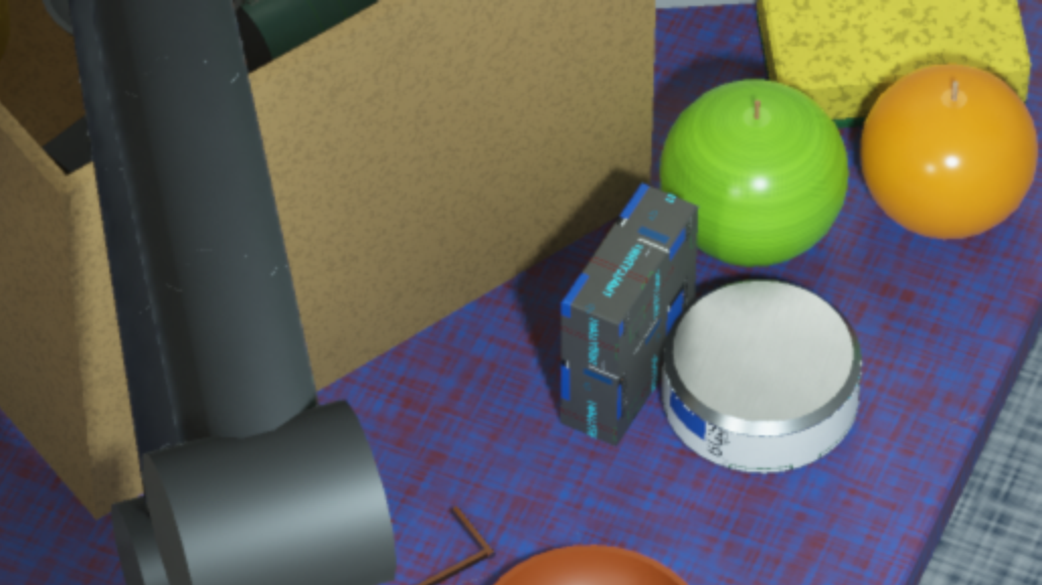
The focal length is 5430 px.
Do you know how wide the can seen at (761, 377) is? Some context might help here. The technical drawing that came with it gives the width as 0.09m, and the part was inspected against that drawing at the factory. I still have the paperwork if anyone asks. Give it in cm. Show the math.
Real size = 9.0 cm (as stated)
No estimate is needed, so the answer is 9.0 cm.
